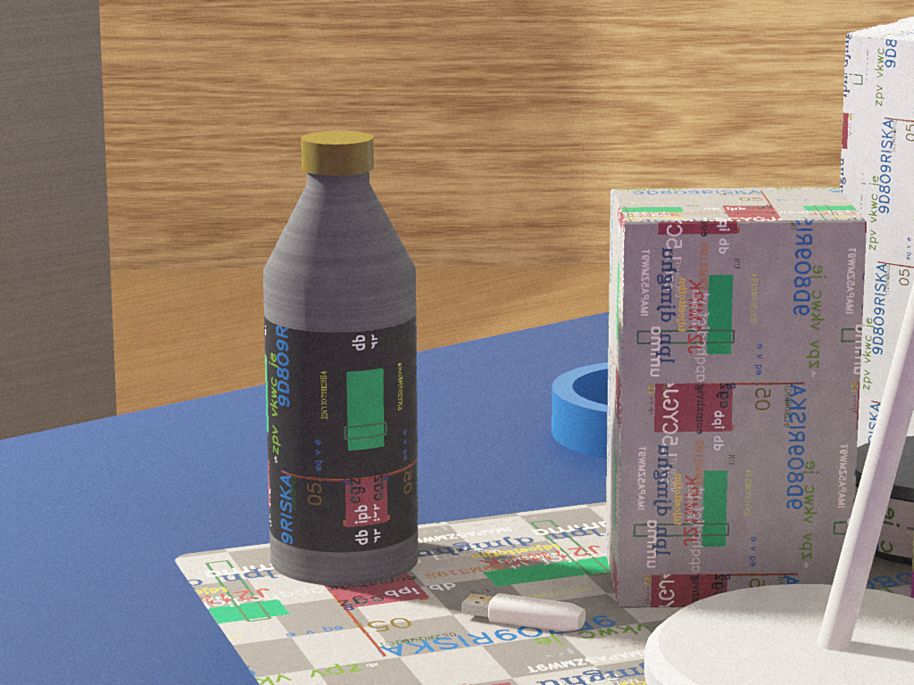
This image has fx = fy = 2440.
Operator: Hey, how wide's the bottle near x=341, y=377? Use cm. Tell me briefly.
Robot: The width across the bottle near x=341, y=377 works out to 6.3 centimeters.
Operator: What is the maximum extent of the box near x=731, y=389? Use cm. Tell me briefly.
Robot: The overall length of the box near x=731, y=389 works out to 16.6 centimeters.
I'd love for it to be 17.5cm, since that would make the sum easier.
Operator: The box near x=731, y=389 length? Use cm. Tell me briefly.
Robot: The span of the box near x=731, y=389 along its longest direction is 16.6 centimeters.
